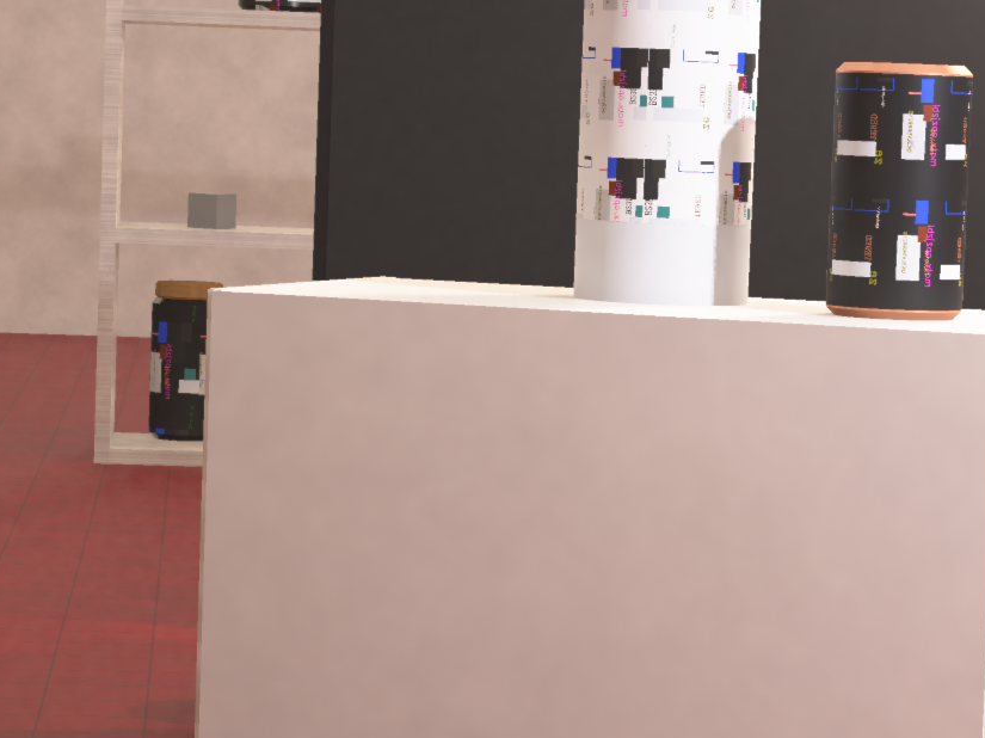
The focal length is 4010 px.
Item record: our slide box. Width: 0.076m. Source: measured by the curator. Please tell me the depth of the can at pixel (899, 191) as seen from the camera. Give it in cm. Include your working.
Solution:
Actual size ≈ 6.5 cm
Endpoints: (831, 188), (966, 194)
Apparent size = √((966 - 831)² + (194 - 188)²) = 135 px
Distance = focal length · actual size / apparent size = 4010 · 6.5 / 135 = 193.1 cm
